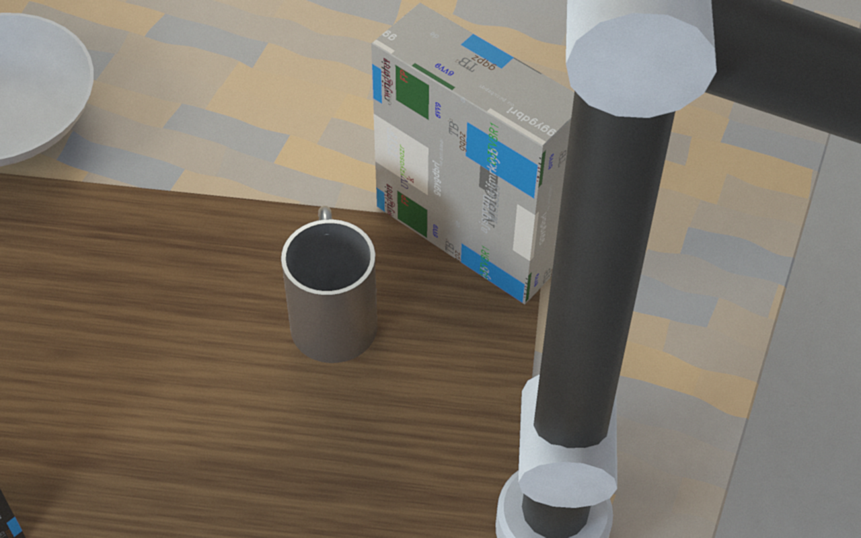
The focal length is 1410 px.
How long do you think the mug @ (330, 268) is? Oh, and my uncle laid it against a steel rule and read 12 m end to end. I think there's been a mix-up: it looks like 12cm, not 12 m.
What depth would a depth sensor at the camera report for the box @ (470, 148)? 102.4cm.
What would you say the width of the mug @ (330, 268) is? 6.6cm.
